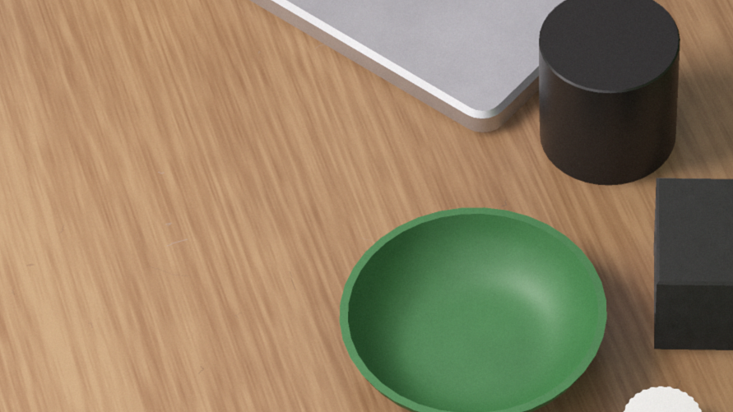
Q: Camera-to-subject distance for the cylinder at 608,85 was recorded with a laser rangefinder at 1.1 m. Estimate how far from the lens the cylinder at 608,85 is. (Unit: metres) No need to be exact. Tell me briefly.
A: I'll go with the given 1.1 m.
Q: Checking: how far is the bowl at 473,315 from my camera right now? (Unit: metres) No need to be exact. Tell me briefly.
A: That's 1.1 m.
